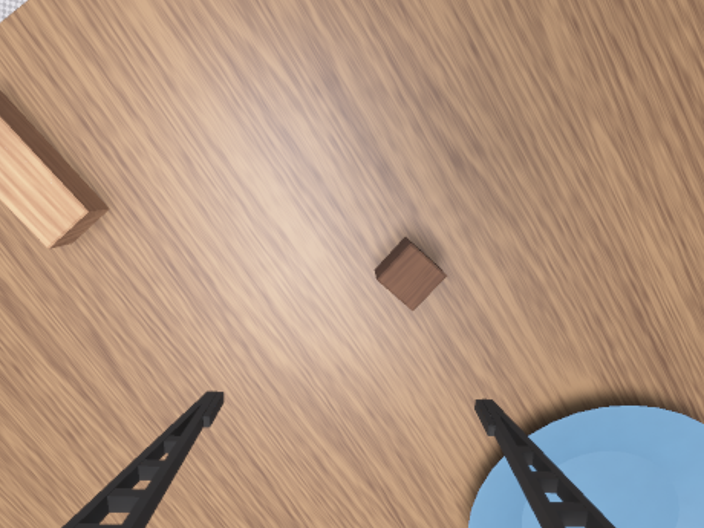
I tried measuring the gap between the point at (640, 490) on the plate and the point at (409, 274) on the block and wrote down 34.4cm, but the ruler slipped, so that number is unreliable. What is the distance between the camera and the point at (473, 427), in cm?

Roughly 30.5cm

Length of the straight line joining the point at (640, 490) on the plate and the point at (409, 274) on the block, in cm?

Roughly 25.6cm

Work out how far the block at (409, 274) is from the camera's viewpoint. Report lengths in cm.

Roughly 24.9cm

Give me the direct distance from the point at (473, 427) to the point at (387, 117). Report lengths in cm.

Roughly 23.1cm

